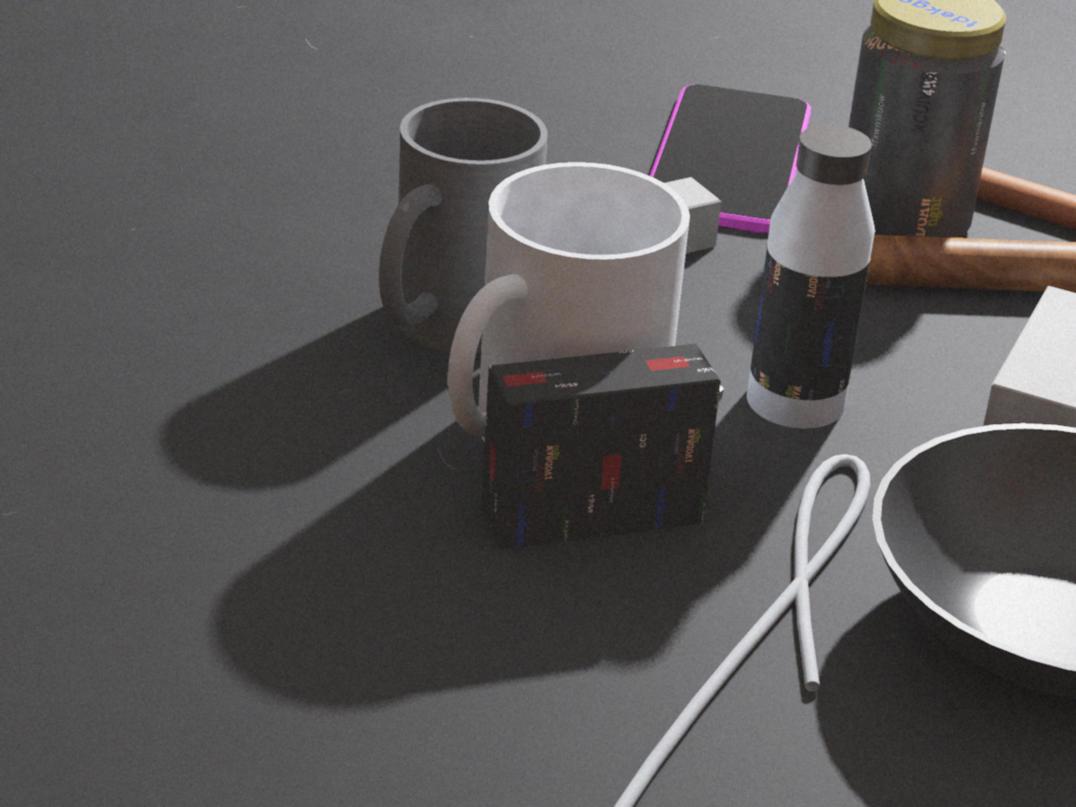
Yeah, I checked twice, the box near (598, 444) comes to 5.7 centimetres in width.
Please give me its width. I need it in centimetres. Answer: 5.7
